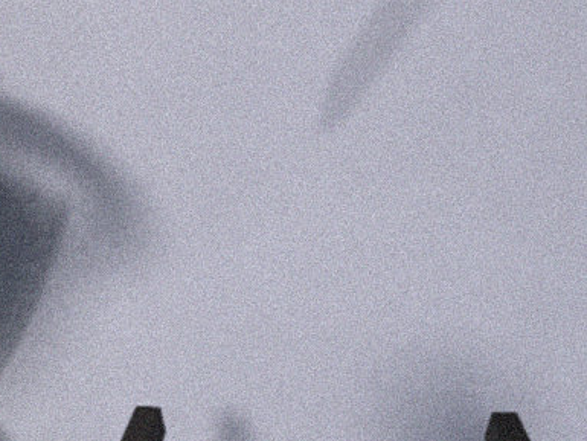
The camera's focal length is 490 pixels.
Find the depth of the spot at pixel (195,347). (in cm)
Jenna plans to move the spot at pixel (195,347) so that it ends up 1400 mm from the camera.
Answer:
About 15.3 centimeters.
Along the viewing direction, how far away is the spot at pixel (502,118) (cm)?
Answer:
About 15.1 centimeters.
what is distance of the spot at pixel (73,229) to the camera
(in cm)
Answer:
About 14.6 centimeters.
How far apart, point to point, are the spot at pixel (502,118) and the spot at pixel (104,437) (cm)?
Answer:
About 16 centimeters.
